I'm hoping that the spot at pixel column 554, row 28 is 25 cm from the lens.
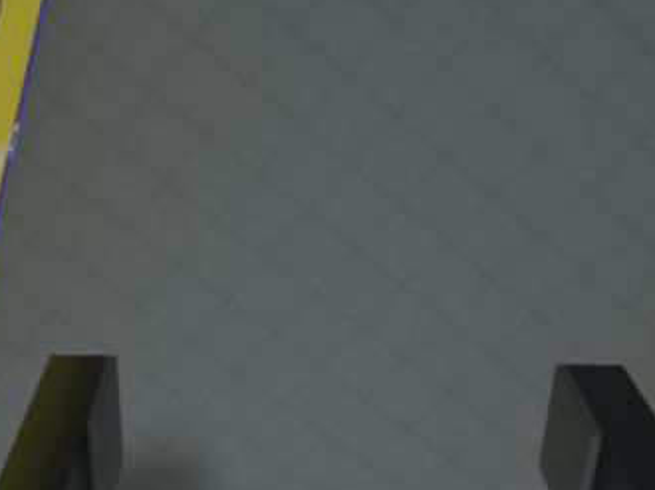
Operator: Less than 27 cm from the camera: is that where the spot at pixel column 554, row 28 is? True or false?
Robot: True
